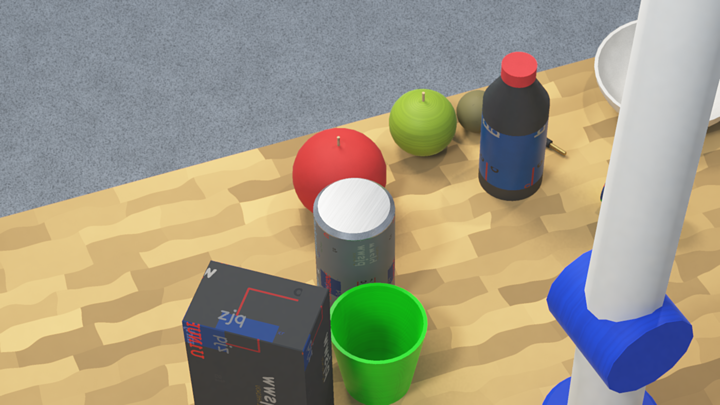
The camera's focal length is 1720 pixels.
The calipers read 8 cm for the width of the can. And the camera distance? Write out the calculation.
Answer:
Actual size ≈ 8.0 cm (from the question)
Edge pixels: (314, 244), (394, 240)
Size in pixels = √((394 − 314)² + (244 − 240)²) = 80 px
Depth = focal length × actual size ÷ size in pixels = 1720 × 8.0 ÷ 80 = 172.0 cm
